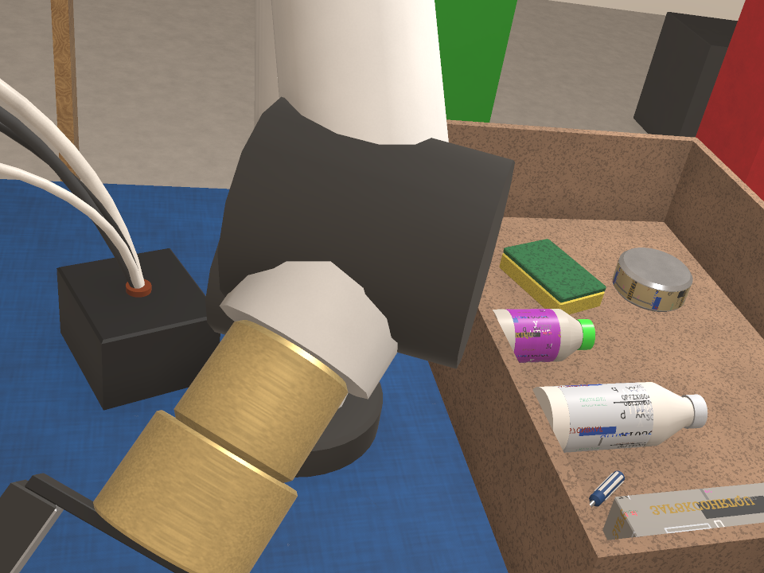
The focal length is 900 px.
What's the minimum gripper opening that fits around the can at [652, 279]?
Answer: 8.1 cm
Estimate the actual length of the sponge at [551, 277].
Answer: 10.9 cm
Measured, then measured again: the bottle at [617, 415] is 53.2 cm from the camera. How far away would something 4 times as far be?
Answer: 212.8 cm
